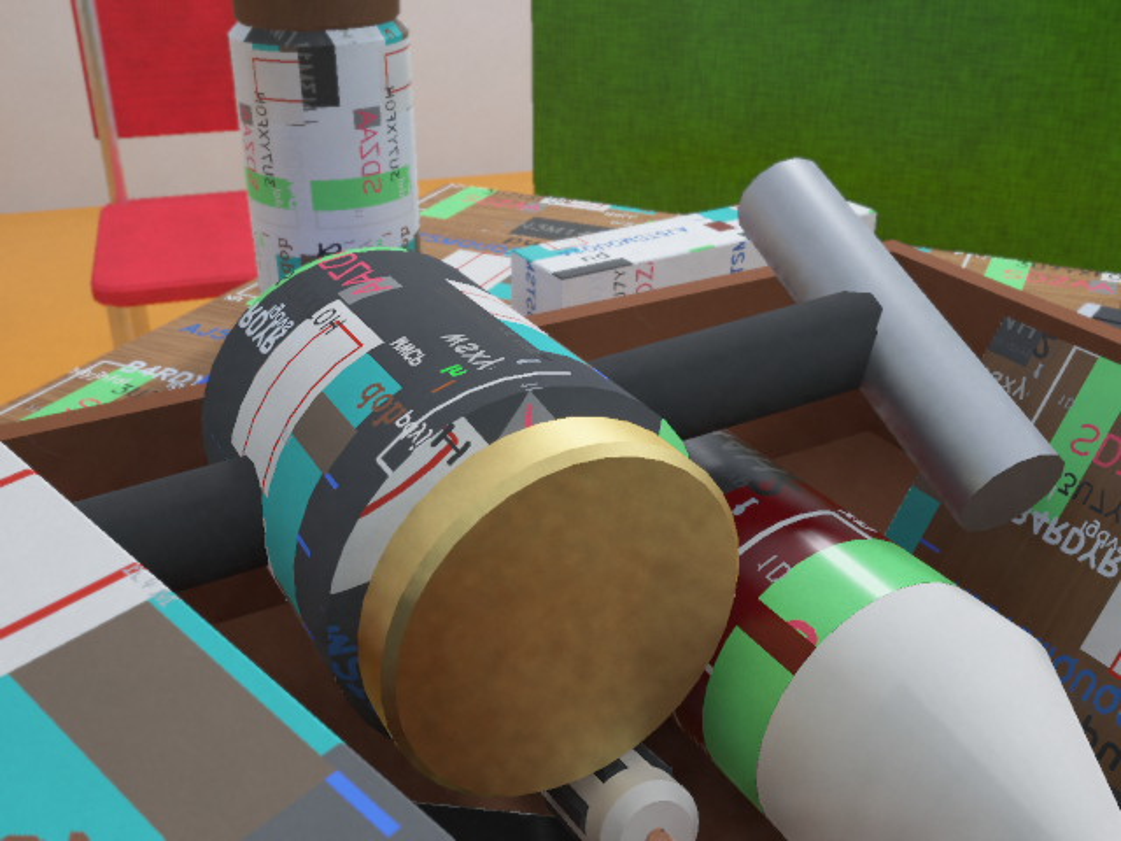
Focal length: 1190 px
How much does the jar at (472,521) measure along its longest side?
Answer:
Roughly 13.3 centimeters
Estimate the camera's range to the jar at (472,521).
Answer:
Roughly 20.2 centimeters
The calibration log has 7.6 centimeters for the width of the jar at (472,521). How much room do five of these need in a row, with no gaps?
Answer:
38 centimeters
